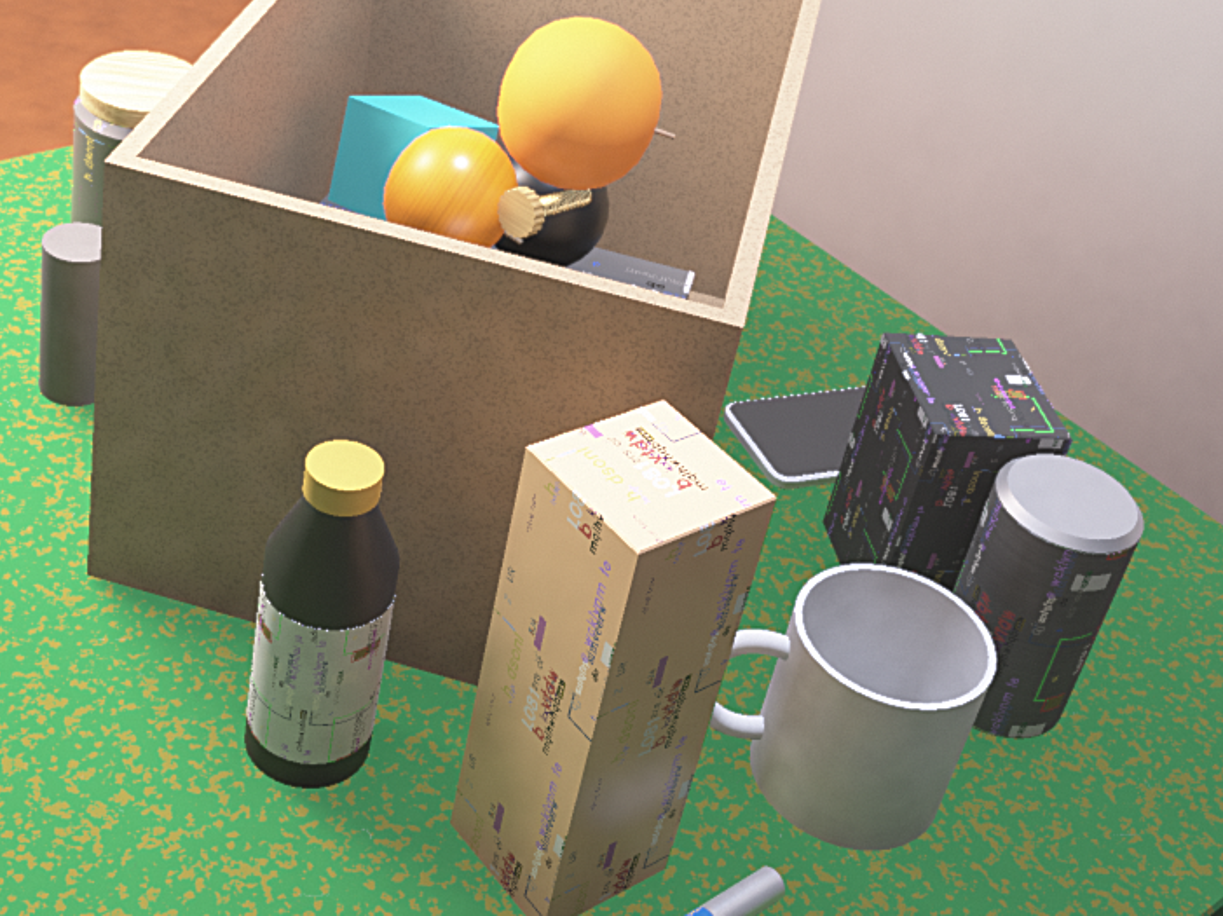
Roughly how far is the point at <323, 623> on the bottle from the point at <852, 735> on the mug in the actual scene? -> 22.2 centimetres
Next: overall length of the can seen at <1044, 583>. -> 13.3 centimetres
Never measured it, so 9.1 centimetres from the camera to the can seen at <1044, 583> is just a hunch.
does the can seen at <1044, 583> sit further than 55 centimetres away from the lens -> yes
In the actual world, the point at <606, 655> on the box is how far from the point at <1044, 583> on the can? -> 25.3 centimetres
